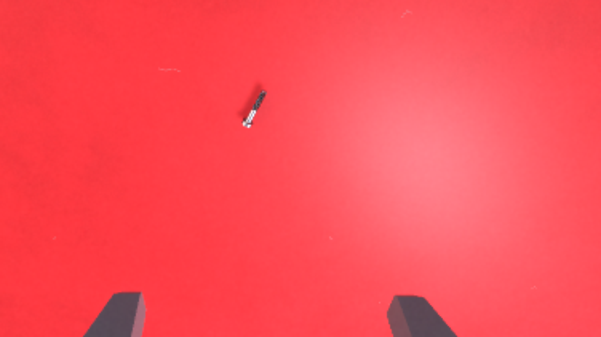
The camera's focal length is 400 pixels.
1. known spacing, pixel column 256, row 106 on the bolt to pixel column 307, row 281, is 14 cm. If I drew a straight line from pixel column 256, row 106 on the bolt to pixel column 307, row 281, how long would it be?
The direct distance between pixel column 256, row 106 on the bolt and pixel column 307, row 281 works out to 14 cm.
